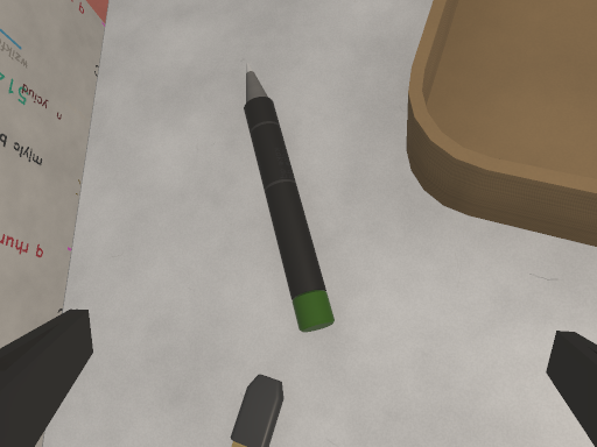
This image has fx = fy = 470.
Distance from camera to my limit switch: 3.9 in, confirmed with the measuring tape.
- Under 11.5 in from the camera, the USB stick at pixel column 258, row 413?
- yep
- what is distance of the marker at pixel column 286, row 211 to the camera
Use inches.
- approx. 7.9 in
